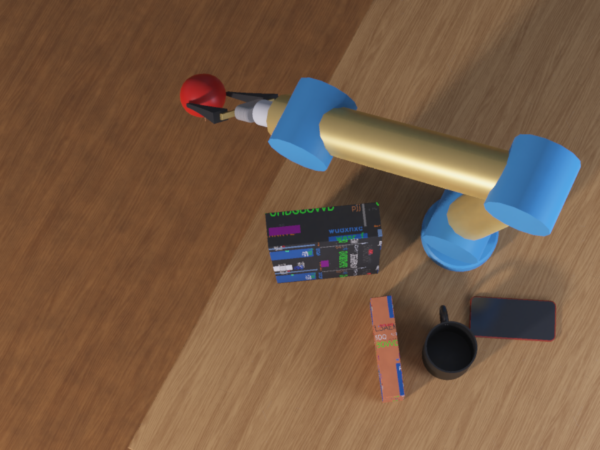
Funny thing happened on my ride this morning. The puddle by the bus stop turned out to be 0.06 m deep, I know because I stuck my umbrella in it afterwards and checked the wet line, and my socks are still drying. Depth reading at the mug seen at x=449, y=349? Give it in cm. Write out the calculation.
True size ≈ 9.3 cm
Opposite edges: (427, 336), (475, 356)
Apparent size = √((475 − 427)² + (356 − 336)²) = 52 px
Focal length ≈ 1320 px
Distance from the camera = focal length × true size / apparent size = 1320 × 9.3 / 52 = 236.1 cm
